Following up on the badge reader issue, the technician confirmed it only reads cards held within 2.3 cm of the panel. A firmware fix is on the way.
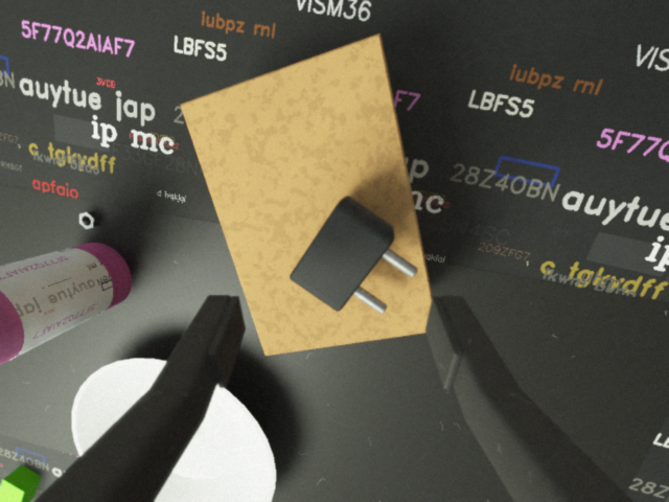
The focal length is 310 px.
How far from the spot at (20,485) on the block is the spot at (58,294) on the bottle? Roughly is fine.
Looks like 24 cm.
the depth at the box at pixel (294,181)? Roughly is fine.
Around 13 cm.
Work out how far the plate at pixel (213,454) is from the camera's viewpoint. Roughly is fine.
Around 23 cm.
